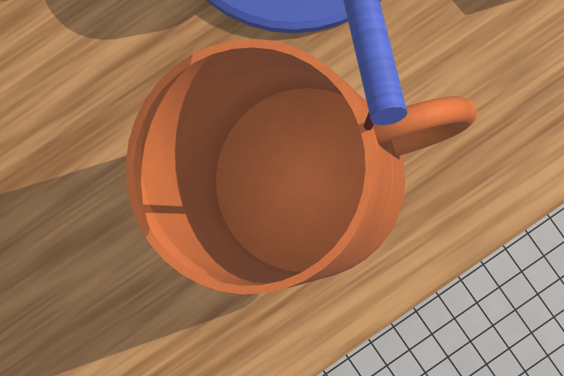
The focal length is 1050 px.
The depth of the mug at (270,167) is 47.7 centimetres.
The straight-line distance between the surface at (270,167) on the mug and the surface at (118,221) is 9.8 centimetres.
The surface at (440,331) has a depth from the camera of 145 centimetres.
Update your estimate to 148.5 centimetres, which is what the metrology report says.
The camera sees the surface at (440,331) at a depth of 148.5 centimetres.
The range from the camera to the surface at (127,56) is 55.2 centimetres.
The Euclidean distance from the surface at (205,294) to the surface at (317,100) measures 12.3 centimetres.
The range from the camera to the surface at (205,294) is 54 centimetres.
